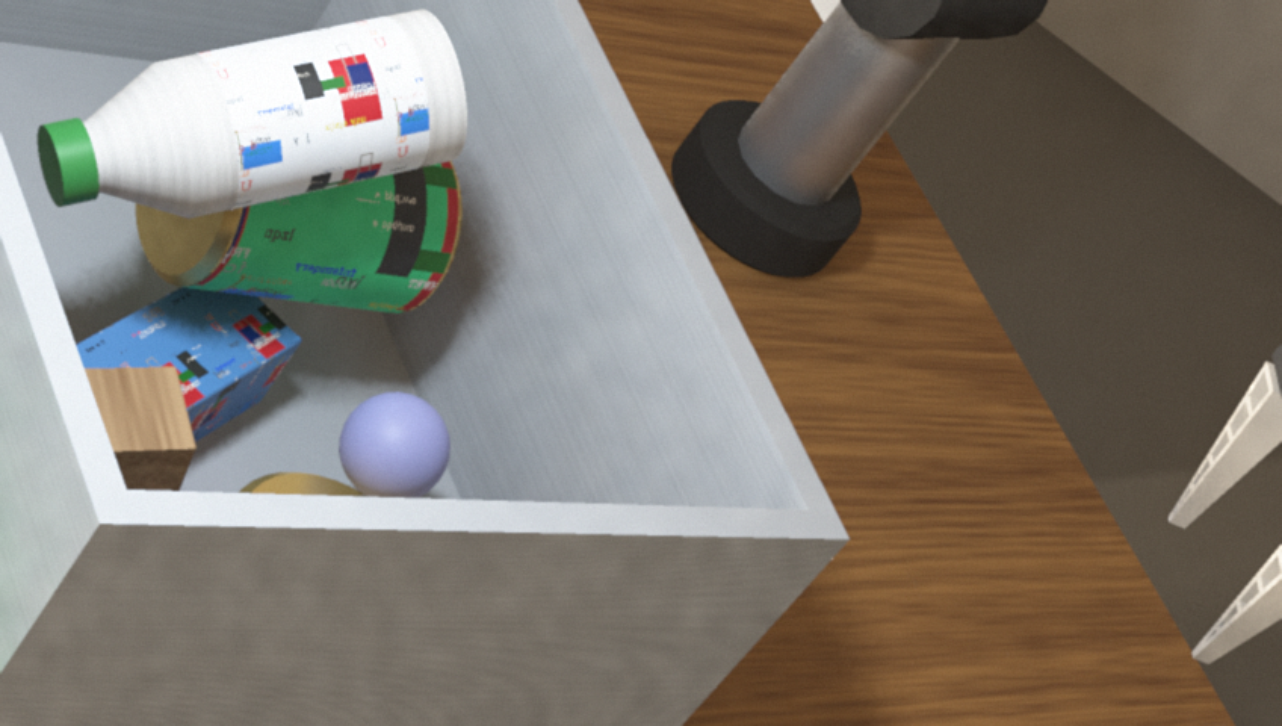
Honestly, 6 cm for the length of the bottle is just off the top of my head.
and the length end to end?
15 cm
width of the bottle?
6 cm
